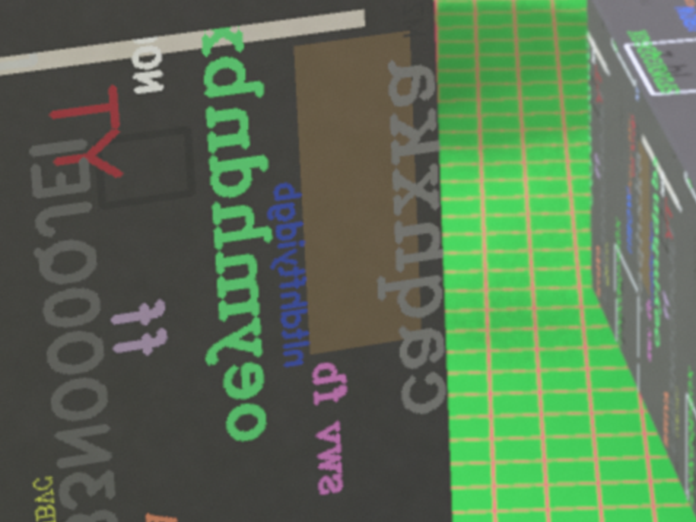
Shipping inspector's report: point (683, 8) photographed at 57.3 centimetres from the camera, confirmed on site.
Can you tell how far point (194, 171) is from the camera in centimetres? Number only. 38.4
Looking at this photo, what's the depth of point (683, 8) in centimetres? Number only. 57.3
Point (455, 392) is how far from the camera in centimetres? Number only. 57.3
